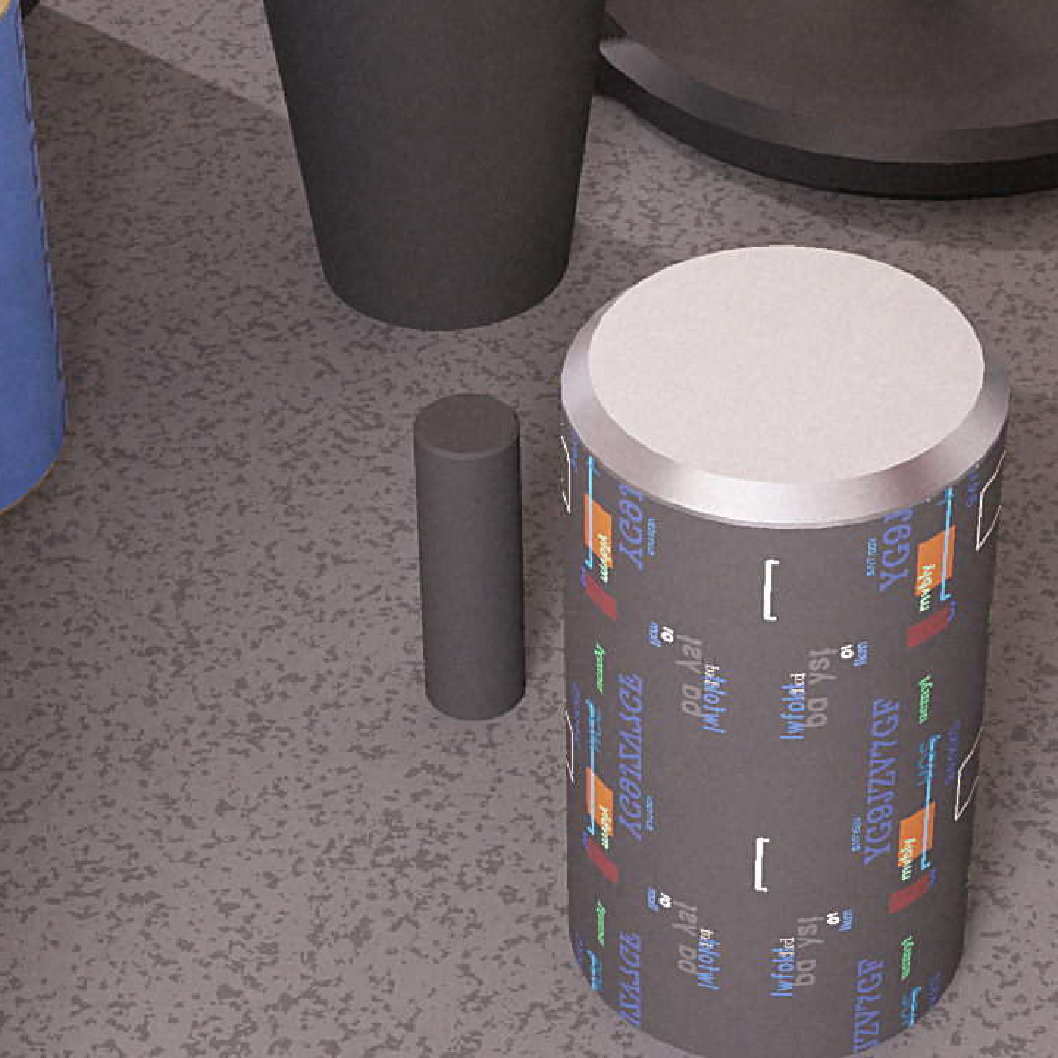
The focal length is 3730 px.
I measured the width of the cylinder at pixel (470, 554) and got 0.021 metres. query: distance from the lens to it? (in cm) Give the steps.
Physical size = 2.1 cm, as given
Opposite edges: (419, 559), (522, 555)
Apparent size = √((522 - 419)² + (559 - 555)²) = 103 px
Depth = focal length × physical size / apparent size = 3730 × 2.1 / 103 = 76.0 cm
